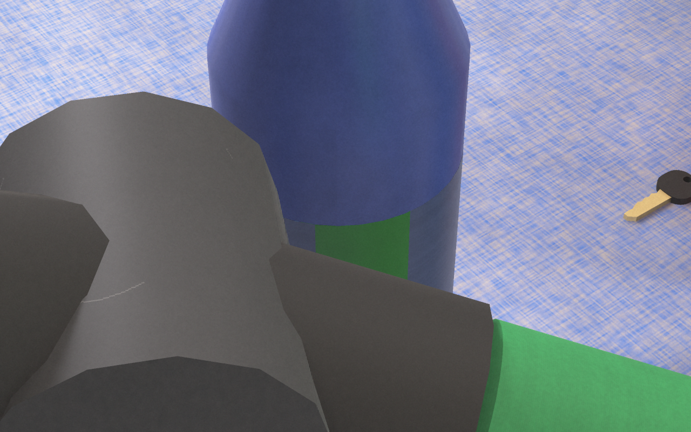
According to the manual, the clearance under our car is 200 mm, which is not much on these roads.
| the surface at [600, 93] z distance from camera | 669 mm. |
